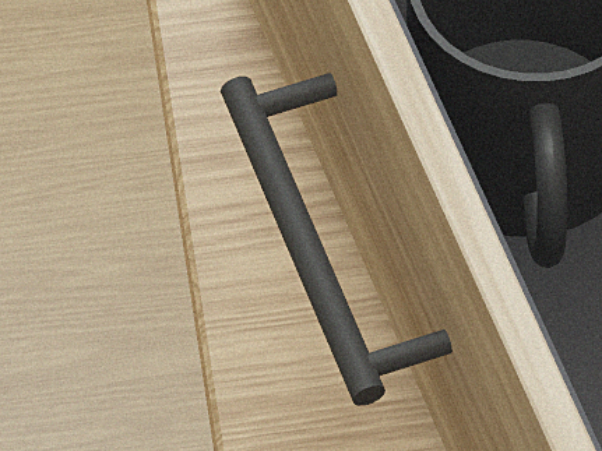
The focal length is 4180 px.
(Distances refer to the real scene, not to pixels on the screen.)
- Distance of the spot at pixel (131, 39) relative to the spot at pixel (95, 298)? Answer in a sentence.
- As the crow flies, the spot at pixel (95, 298) to the spot at pixel (131, 39) is 0.18 meters.
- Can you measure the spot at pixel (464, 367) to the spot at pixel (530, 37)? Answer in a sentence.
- From the spot at pixel (464, 367) to the spot at pixel (530, 37) it is 0.18 meters.
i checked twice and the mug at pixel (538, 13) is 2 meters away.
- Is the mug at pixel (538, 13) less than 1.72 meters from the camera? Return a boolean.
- false
